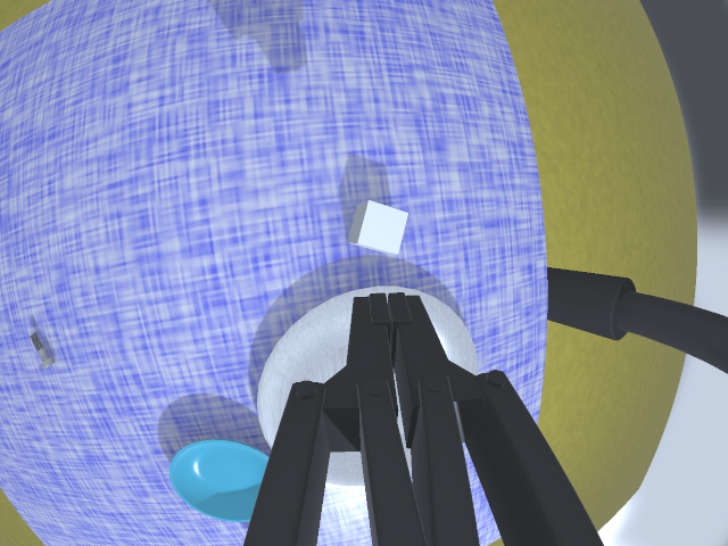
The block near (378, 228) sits 0.2 m from the camera.
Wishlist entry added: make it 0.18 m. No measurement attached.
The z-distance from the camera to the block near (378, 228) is 0.2 m.
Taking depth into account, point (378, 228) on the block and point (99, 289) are 0.214 m apart.
